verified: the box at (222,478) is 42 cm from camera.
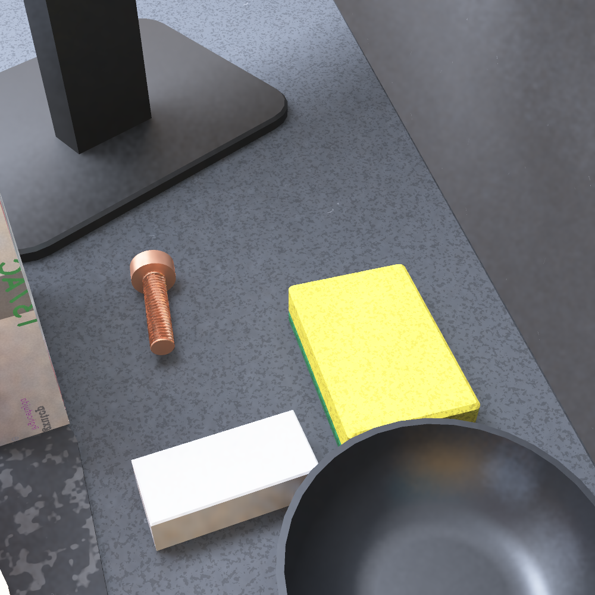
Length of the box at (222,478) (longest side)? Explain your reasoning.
Depth = 42.0 cm (from the question)
Edge pixels: (143, 505), (313, 452)
Size in pixels = sqrt((313 - 143)^2 + (505 - 452)^2) = 178 px
Focal length ≈ 840 px
Actual size = depth * size in pixels / focal length = 42.0 * 178 / 840 = 8.9 cm
